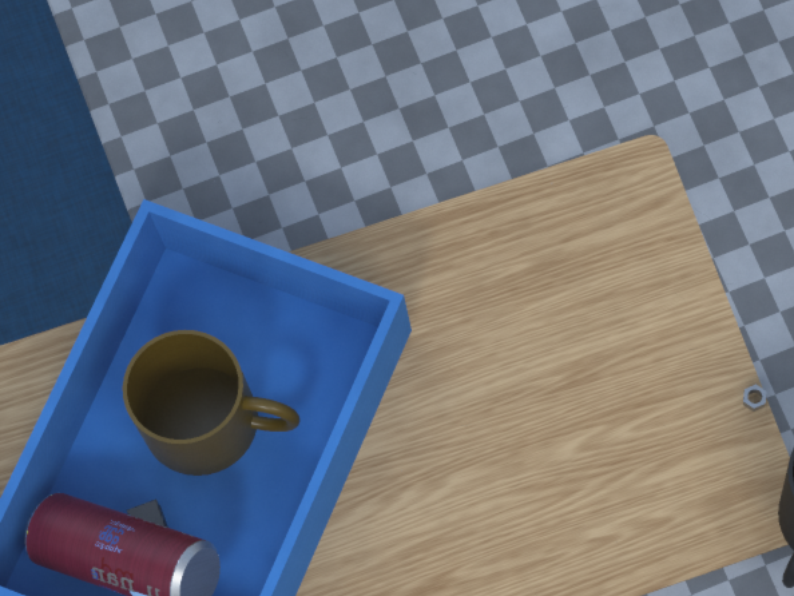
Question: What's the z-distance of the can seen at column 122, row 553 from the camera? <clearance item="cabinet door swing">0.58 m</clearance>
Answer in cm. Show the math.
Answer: True span ≈ 5.2 cm
Edge pixels: (110, 589), (134, 517)
Apparent span = √((134 - 110)² + (589 - 517)²) = 76 px
Focal length ≈ 2550 px
Depth = focal length × true span / apparent span = 2550 × 5.2 / 76 = 174.5 cm
